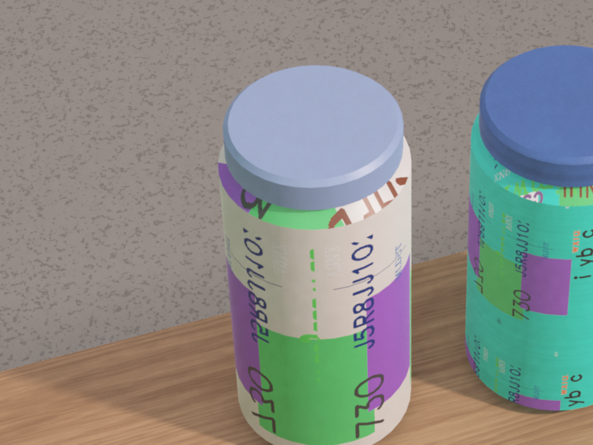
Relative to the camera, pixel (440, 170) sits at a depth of 228.1cm.
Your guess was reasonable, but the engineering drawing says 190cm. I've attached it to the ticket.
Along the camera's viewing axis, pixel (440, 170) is 190cm out.
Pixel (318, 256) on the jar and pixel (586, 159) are 8.5cm apart.
